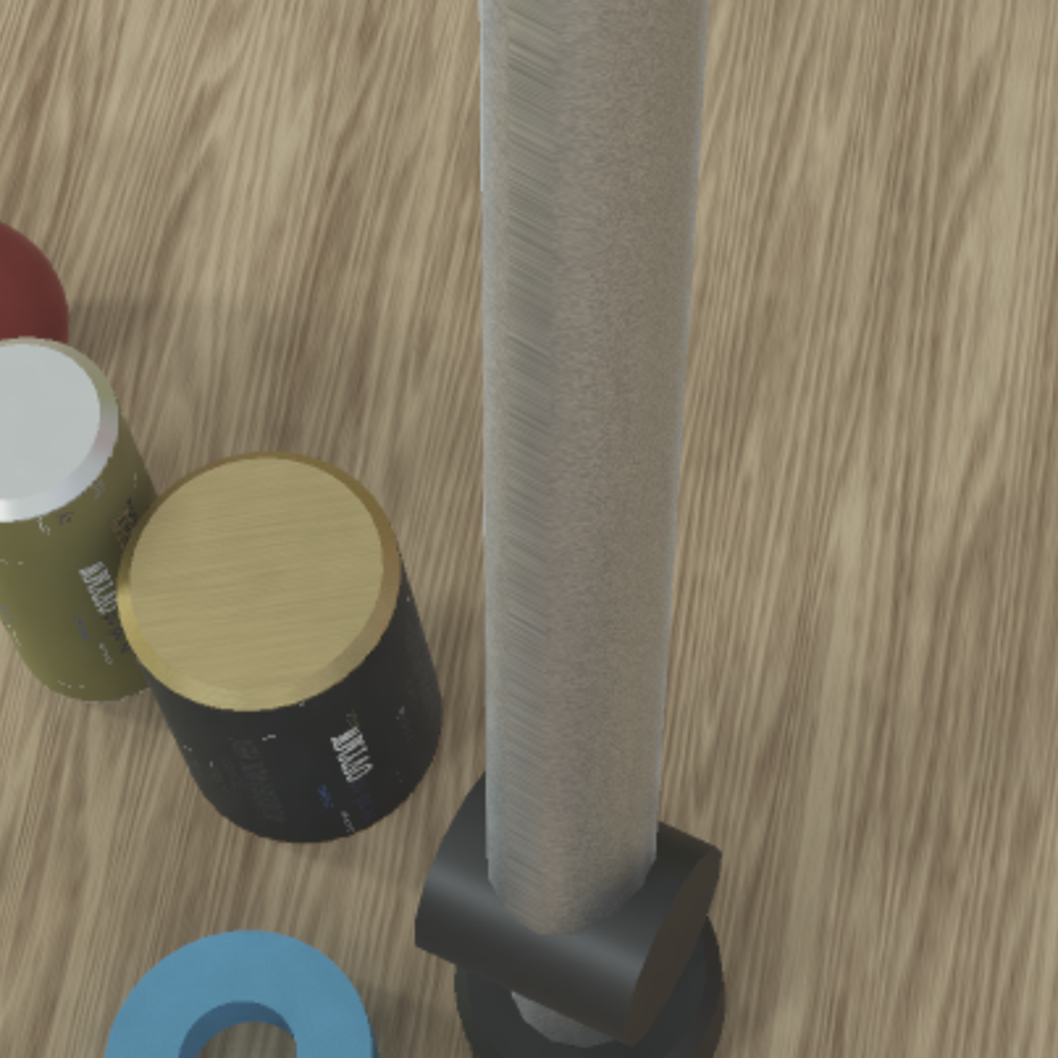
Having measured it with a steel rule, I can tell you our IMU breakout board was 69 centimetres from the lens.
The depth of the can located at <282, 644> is 96 centimetres.
